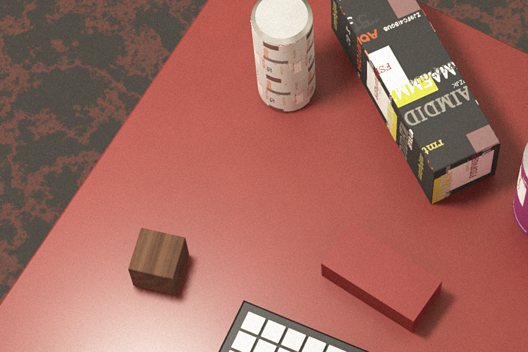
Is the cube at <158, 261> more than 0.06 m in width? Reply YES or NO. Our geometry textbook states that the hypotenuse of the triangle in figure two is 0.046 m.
NO
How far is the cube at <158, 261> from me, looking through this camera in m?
1.5 m
